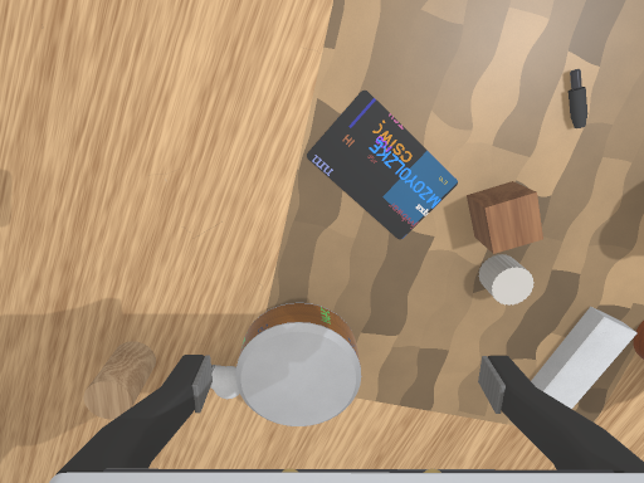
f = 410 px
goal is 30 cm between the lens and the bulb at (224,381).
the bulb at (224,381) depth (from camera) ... 29 cm
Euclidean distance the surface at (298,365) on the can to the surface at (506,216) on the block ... 16 cm
